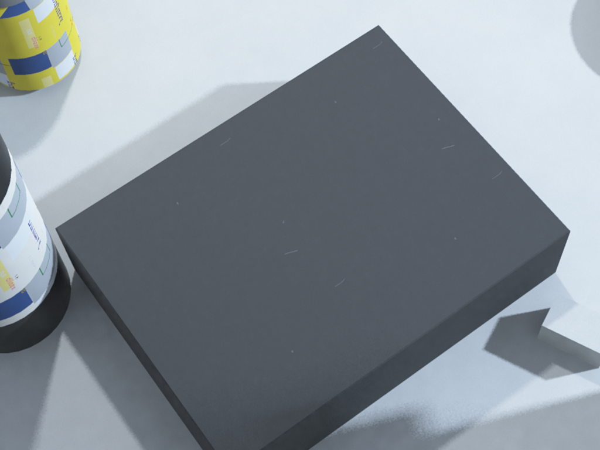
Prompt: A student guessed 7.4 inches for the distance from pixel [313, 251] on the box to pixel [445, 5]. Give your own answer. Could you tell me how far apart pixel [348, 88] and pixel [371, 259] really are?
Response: Around 4.5 inches

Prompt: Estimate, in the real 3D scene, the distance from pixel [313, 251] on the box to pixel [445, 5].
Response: Around 9.3 inches

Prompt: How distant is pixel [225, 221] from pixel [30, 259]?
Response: Around 4.4 inches

